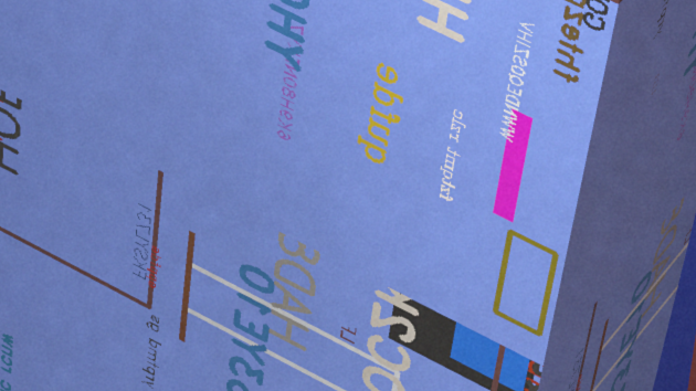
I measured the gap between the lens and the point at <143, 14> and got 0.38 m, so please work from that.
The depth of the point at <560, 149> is 0.356 m.
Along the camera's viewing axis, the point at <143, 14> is 0.38 m out.
